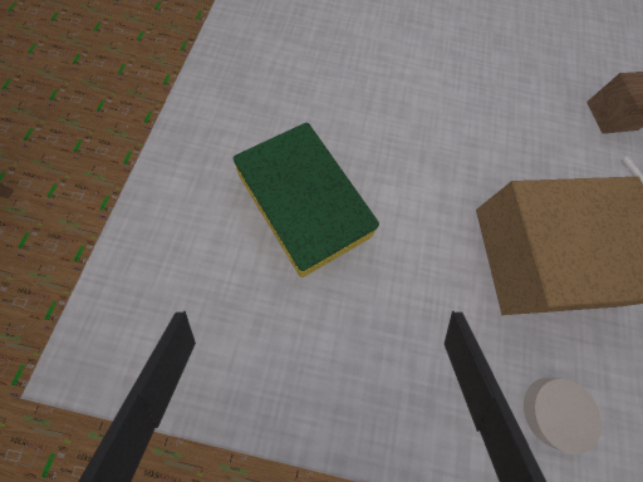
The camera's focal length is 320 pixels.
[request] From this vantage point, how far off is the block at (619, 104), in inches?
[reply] 10.5 in
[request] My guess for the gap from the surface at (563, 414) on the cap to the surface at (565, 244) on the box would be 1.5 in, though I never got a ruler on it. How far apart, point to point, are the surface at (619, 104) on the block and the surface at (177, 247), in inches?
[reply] 14.5 in
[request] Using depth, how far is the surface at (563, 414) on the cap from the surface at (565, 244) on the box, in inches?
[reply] 4.1 in
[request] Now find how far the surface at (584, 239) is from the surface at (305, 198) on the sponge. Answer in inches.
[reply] 6.9 in
